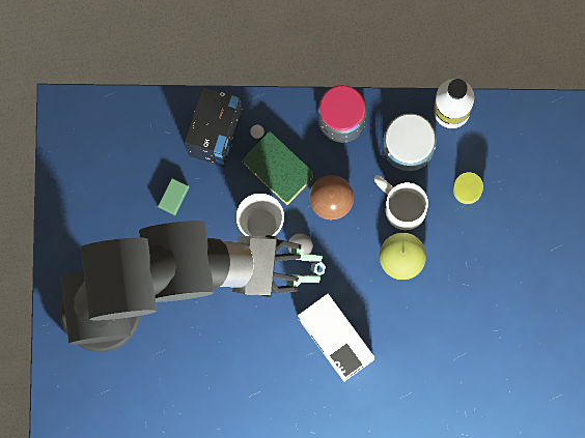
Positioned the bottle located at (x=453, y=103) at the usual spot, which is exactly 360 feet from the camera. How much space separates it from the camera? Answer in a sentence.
It looks closer to 16 feet, so I'd double-check that 360 feet.
